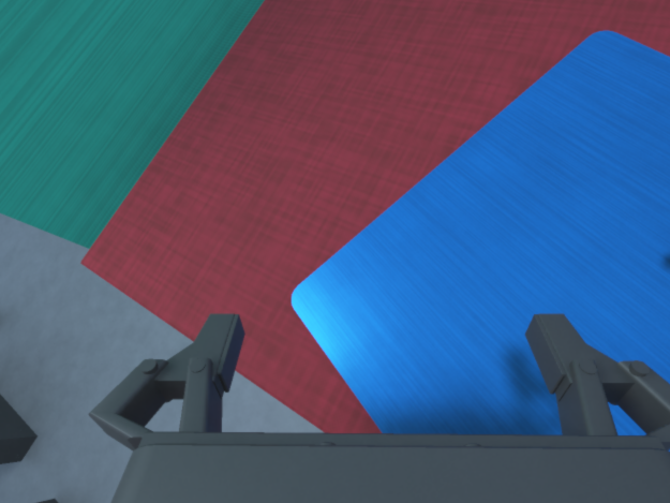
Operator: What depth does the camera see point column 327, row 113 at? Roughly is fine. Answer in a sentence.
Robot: I'd estimate 10 in.
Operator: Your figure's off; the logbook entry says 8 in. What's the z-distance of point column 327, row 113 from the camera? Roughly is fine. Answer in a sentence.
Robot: It's 8 in.
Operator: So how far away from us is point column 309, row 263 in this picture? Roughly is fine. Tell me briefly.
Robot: 7 in from the camera.
